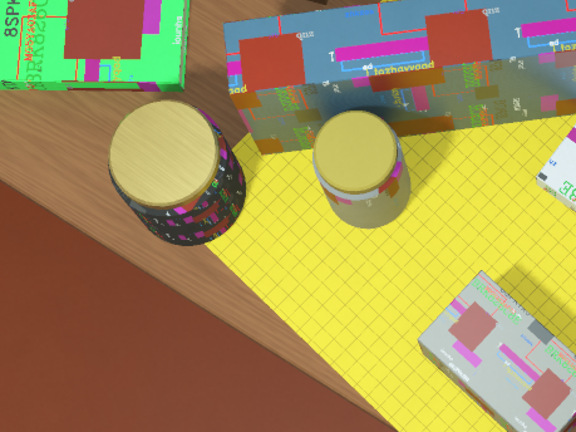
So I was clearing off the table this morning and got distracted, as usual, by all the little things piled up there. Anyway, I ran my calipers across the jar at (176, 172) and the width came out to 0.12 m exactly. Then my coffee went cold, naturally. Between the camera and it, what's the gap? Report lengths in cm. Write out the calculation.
True size: about 12.0 cm (your figure)
Edge pixels: (130, 207), (224, 137)
Apparent size = sqrt((224 - 130)^2 + (207 - 137)^2) = 117 px
Focal length: about 2290 px
Depth = focal length * true size / apparent size = 2290 * 12.0 / 117 = 234.9 cm
